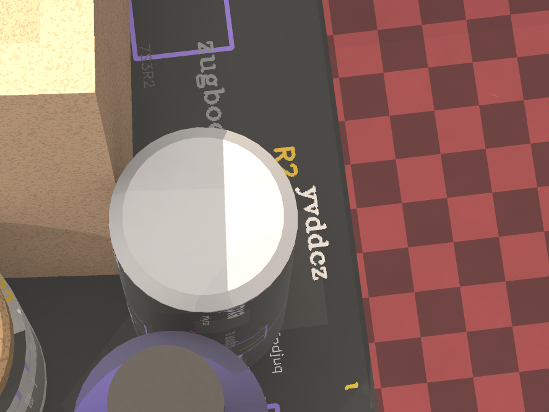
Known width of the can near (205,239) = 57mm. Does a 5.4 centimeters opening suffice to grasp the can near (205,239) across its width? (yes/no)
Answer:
no
